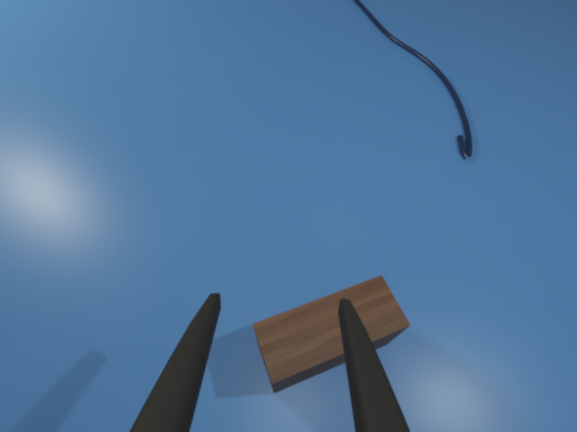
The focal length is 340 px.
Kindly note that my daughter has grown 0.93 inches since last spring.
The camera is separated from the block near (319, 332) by 8.3 inches.
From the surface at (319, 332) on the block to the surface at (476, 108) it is 14.1 inches.
